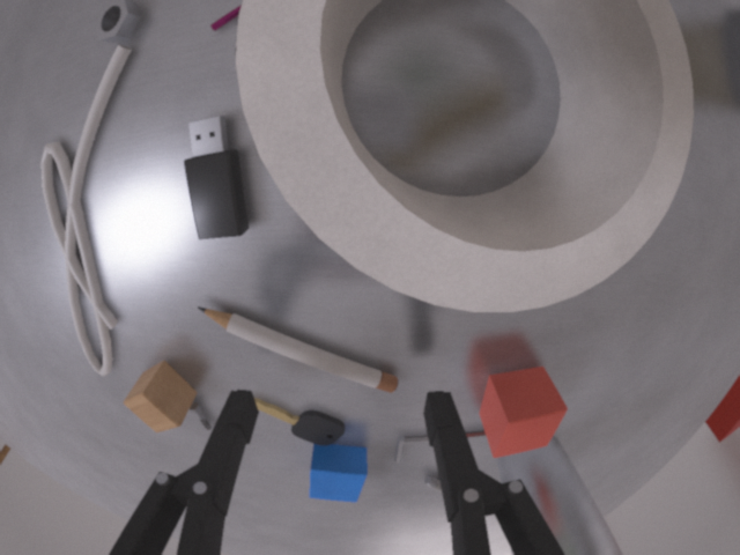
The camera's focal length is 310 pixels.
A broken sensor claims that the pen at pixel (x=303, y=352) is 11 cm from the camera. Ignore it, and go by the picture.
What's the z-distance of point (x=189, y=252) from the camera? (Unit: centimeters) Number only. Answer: 11
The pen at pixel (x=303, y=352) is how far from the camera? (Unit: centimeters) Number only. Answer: 12
